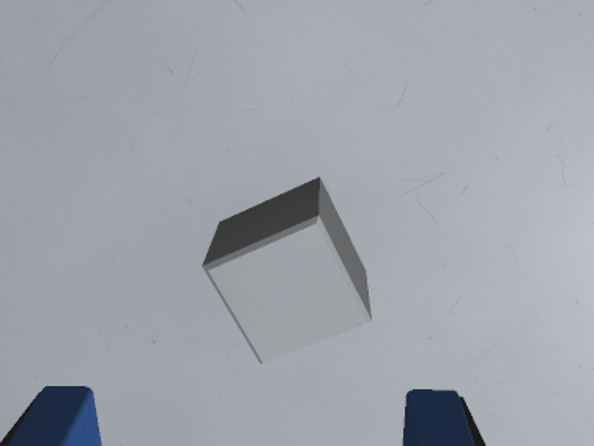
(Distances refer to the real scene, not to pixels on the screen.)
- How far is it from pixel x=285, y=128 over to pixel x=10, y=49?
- approximately 0.09m
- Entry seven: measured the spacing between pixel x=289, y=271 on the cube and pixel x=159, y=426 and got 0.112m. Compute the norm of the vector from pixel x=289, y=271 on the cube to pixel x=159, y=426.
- 0.112m
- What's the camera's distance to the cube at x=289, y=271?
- approximately 0.196m
